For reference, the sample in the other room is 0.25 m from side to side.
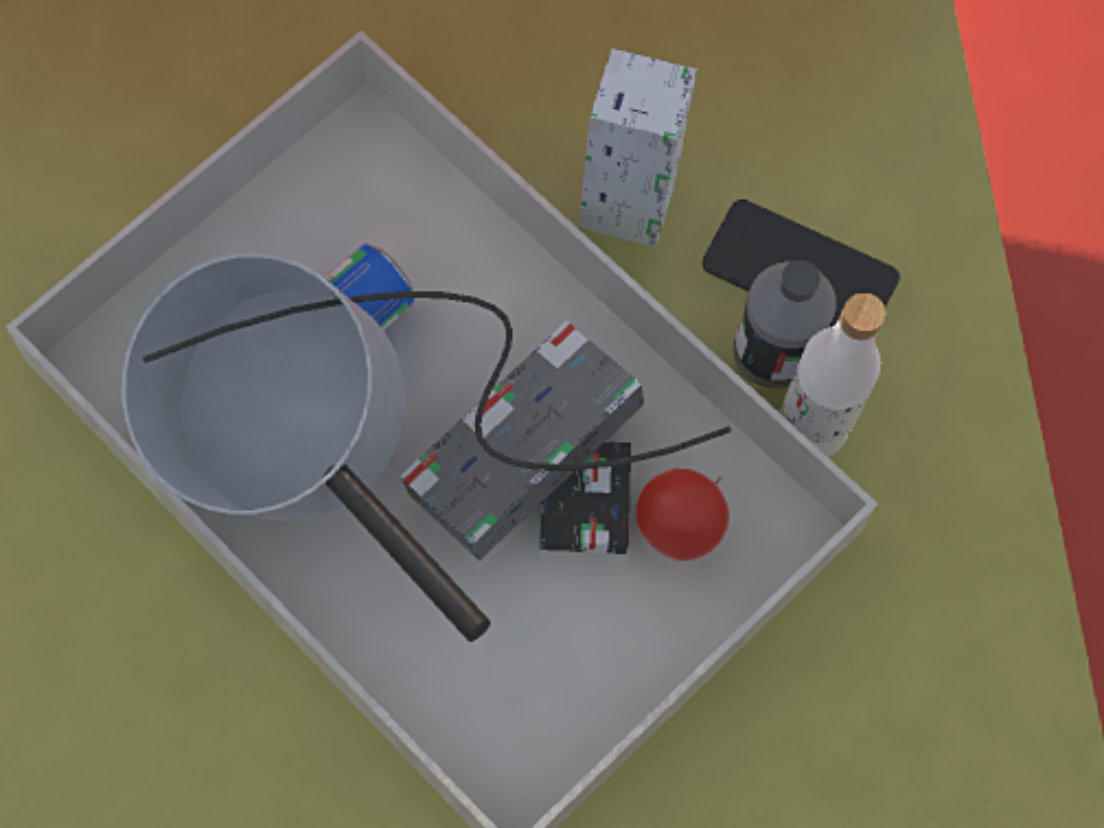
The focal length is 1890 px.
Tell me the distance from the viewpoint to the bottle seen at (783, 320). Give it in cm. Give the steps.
Actual span ≈ 5.9 cm
Edge pixels: (747, 298), (808, 341)
Span in pixels = √((808 - 747)² + (341 - 298)²) = 75 px
Depth = focal length · actual span / span in pixels = 1890 · 5.9 / 75 = 148.7 cm
